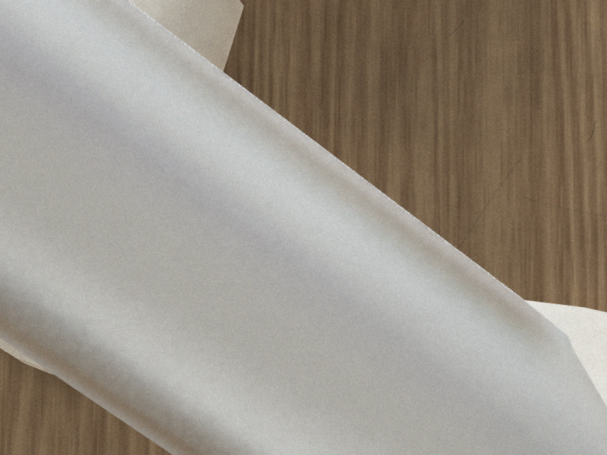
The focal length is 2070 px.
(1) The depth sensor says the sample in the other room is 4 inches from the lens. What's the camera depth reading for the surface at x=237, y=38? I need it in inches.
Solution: 30.2
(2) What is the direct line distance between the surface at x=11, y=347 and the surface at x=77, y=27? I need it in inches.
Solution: 13.8
